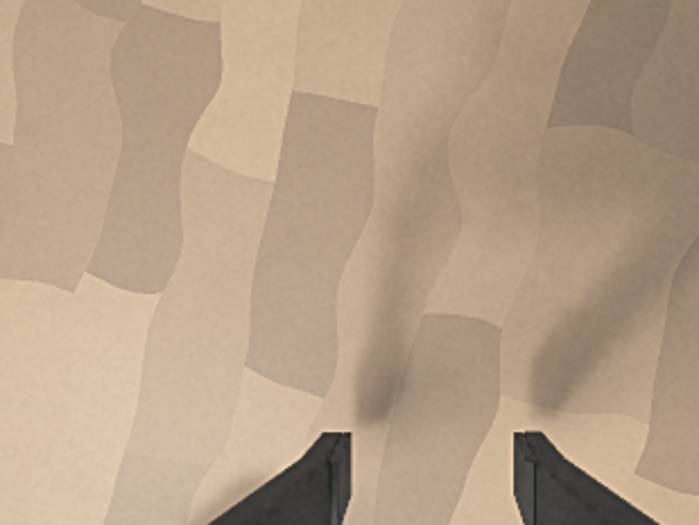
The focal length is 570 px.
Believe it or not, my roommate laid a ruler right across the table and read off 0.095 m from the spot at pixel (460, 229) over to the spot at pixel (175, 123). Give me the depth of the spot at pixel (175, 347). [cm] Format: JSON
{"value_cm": 19.1}
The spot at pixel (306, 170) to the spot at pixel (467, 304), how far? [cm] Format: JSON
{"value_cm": 6.6}
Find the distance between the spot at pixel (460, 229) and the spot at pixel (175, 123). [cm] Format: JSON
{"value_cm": 9.5}
